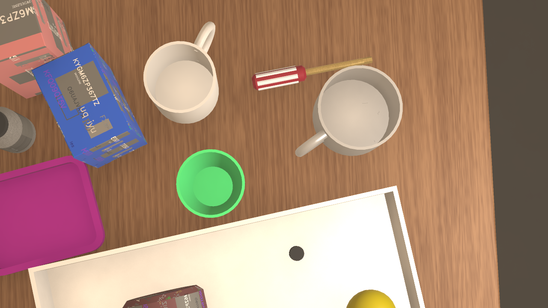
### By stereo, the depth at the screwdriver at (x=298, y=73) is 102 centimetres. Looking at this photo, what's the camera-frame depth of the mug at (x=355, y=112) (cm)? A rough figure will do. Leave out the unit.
103

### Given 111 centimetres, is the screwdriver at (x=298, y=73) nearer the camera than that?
Yes

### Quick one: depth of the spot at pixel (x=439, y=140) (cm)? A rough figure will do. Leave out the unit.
104

